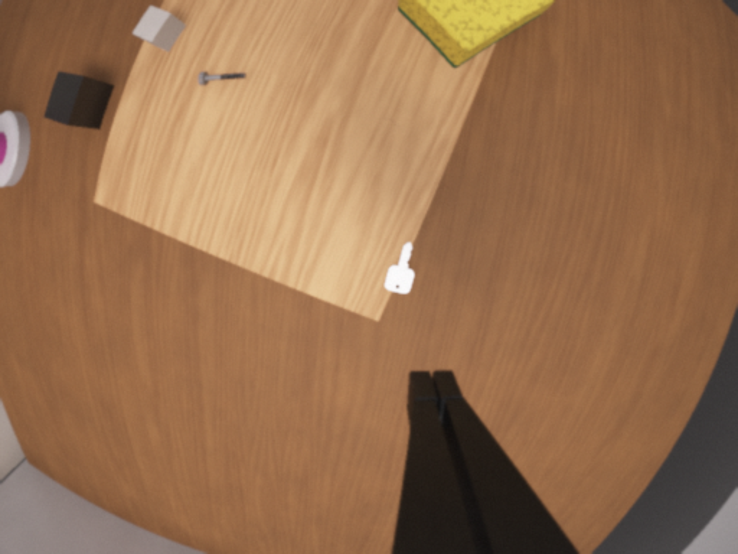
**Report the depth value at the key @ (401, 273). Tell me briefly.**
Roughly 25.9 cm.

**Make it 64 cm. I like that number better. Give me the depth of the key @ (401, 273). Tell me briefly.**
Estimated at 25.9 cm.

